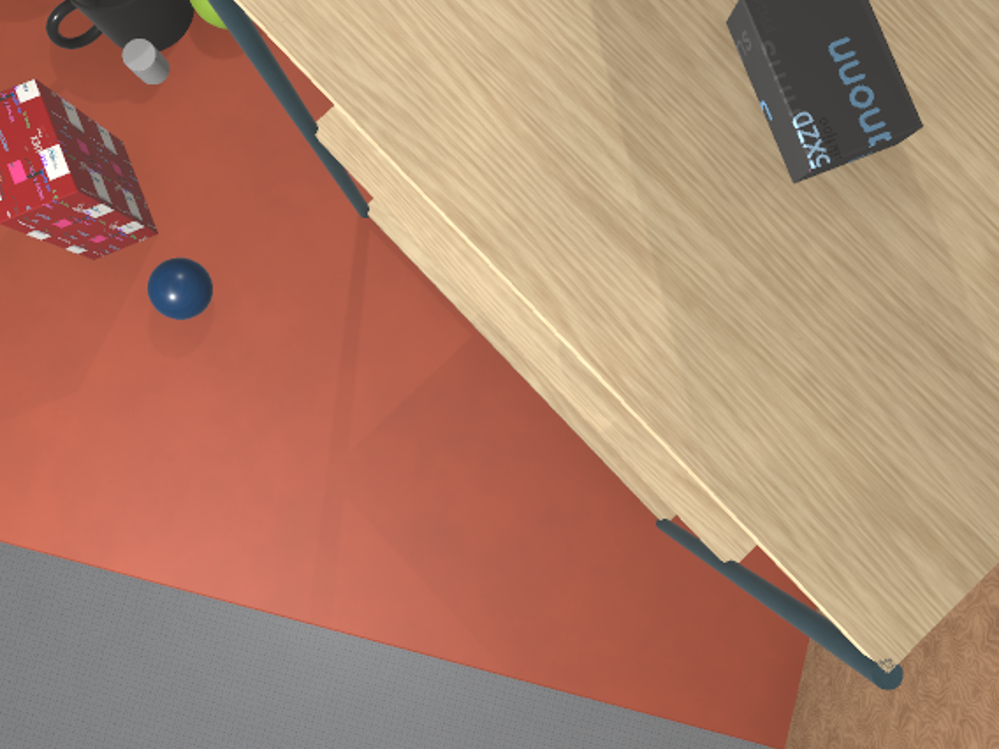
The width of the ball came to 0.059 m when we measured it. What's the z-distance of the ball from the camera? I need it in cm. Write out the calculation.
True size = 5.9 cm (your figure)
Edge pixels: (148, 289), (211, 289)
Size in the image = 211 - 148 = 63 px
Focal length ≈ 910 px
Depth = focal length * true size / size in the image = 910 * 5.9 / 63 = 85.2 cm
